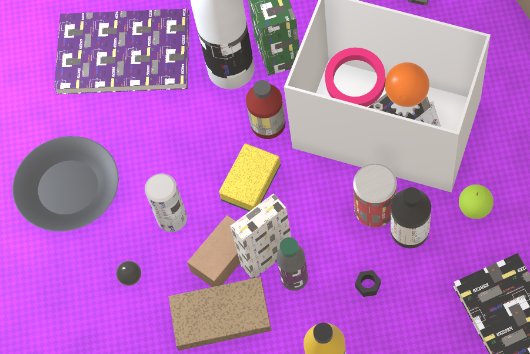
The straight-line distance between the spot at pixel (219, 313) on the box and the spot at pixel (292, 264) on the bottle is 0.16 m.
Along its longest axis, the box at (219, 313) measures 0.16 m.
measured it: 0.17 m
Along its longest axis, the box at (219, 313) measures 0.17 m.
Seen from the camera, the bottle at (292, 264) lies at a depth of 2.13 m.
